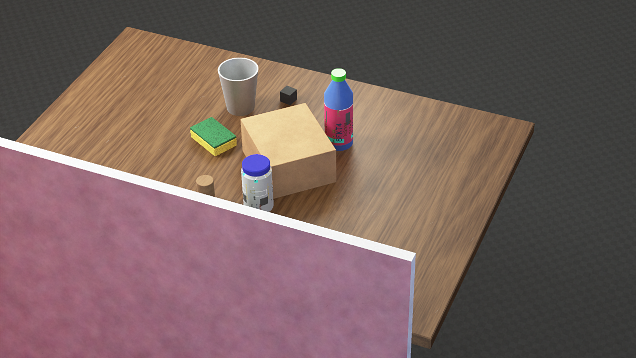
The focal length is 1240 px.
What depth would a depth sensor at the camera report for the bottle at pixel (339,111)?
The distance between the lens and the bottle at pixel (339,111) is 8.6 ft.
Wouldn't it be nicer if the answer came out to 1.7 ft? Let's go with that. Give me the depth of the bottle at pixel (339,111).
The depth of the bottle at pixel (339,111) is 8.6 ft.
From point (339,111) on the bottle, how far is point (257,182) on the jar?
The segment joining point (339,111) on the bottle and point (257,182) on the jar has a length of 0.9 ft.
